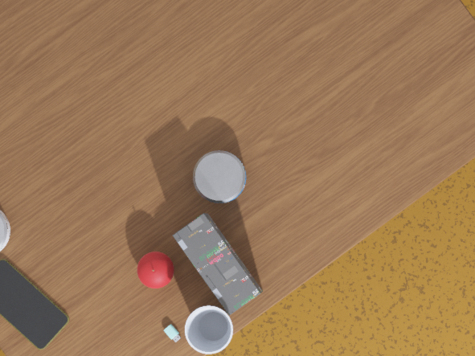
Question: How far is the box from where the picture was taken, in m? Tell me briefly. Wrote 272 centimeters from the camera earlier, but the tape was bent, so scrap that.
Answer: It's 2.69 m away.

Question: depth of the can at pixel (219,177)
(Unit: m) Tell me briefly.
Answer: It's about 2.75 m away.

